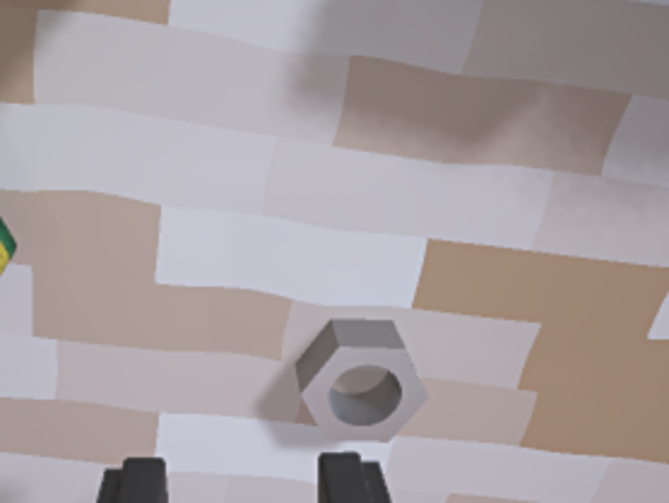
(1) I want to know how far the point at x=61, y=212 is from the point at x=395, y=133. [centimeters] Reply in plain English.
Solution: 7.3 cm or so.
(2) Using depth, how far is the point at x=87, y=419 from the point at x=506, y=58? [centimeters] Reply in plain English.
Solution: My estimate is 12.6 cm.
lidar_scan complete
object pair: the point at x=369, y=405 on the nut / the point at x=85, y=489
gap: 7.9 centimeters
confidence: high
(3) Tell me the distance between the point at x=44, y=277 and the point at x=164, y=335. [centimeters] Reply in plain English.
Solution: Straight line: 3.1 cm.
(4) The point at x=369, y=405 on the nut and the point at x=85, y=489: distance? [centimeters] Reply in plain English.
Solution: It comes to 7.9 cm.
